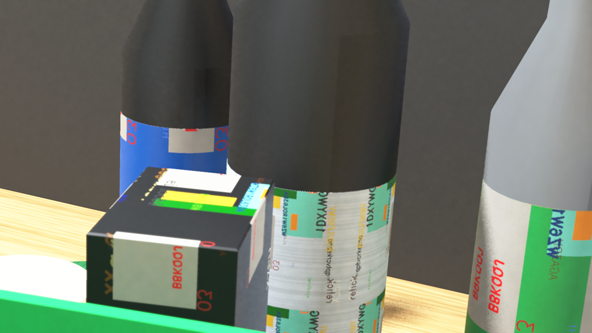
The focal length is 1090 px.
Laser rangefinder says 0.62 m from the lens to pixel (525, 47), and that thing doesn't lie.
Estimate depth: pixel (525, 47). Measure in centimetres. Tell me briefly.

62 cm from the camera.

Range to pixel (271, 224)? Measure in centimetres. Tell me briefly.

It's 41.9 cm away.

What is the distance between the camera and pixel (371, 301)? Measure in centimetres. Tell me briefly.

47.4 cm from the camera.

